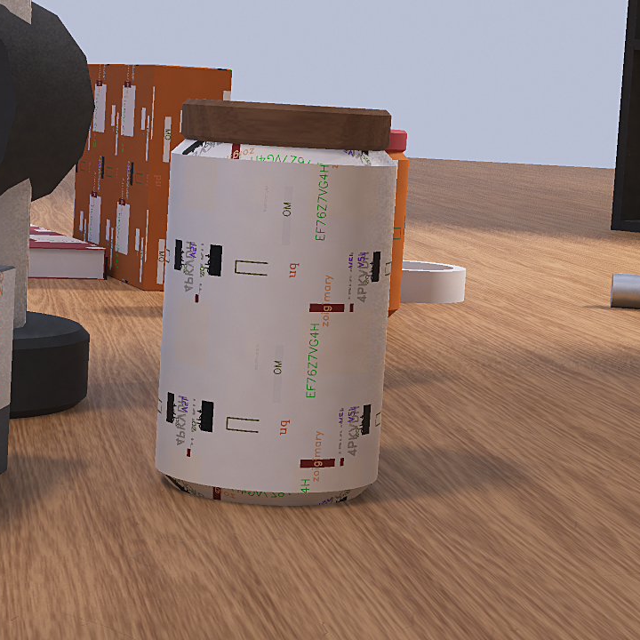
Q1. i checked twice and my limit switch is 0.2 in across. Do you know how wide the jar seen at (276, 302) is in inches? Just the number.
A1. 3.2

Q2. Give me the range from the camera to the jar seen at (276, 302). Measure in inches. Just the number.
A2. 26.6

